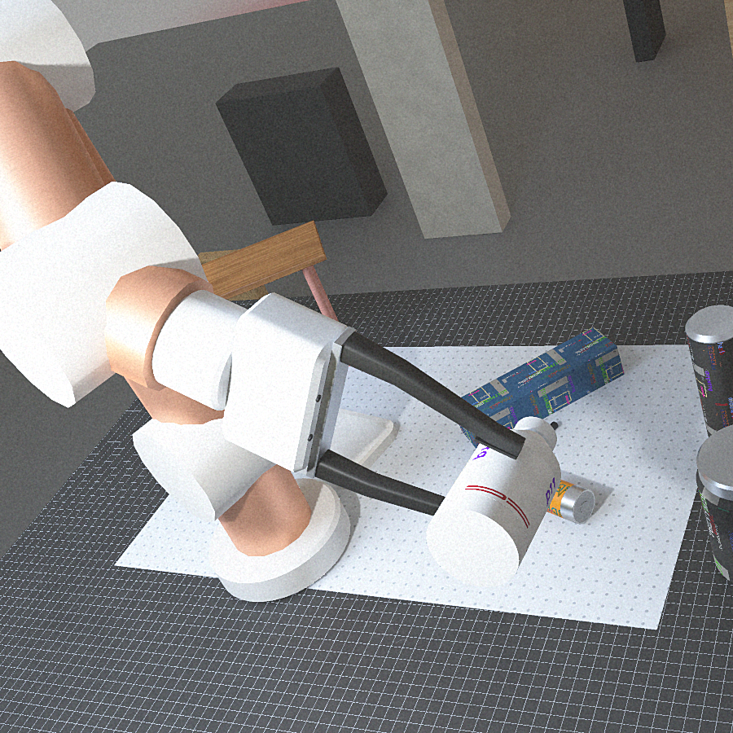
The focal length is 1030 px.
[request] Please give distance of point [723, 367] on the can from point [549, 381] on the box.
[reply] 21.4 cm.
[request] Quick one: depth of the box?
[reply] 105.9 cm.
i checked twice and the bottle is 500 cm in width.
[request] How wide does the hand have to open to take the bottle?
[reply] Roughly 5.6 cm. The 500 cm figure must have the wrong number or unit.
